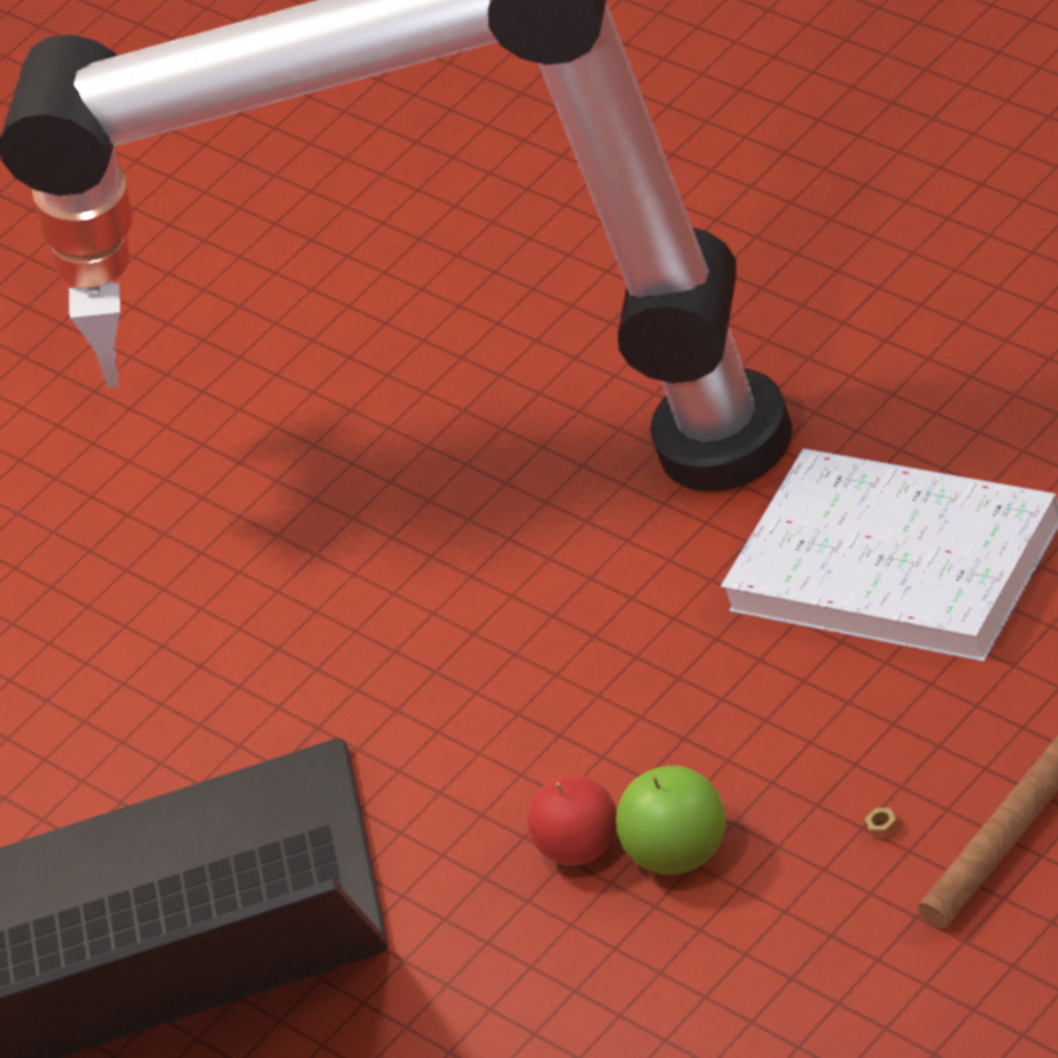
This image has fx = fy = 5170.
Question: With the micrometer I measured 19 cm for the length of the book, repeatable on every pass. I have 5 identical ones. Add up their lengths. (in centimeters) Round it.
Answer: 95

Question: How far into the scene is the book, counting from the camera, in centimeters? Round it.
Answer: 336

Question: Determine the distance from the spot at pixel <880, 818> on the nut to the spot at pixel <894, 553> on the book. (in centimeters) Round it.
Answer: 21

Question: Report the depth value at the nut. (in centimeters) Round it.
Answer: 323

